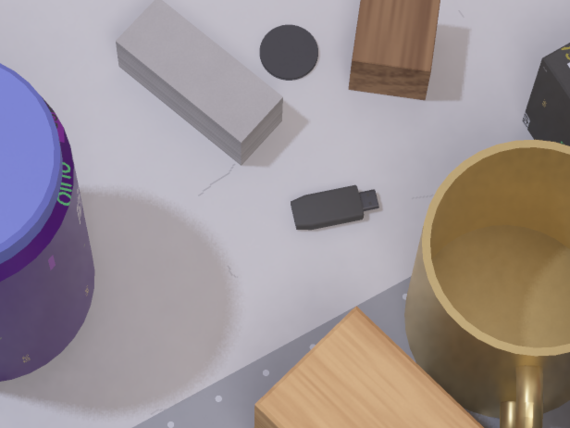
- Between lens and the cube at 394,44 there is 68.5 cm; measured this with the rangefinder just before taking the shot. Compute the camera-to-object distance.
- Based on your figure, 68.5 cm.
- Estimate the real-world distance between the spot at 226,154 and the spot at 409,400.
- Straight line: 12.1 cm.
